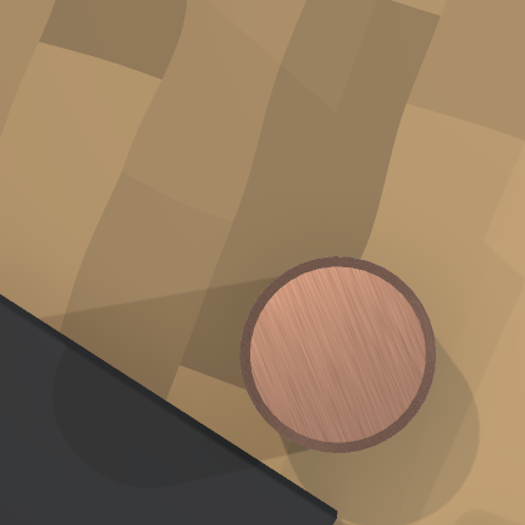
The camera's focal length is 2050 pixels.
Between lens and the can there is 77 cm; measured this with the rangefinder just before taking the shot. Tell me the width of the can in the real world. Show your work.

Depth ≈ 77.0 cm (as stated)
Edge pixels: (241, 354), (435, 354)
Span in the image = 435 - 241 = 194 px
Physical span = depth · span in the image / focal length = 77.0 · 194 / 2050 = 7.3 cm
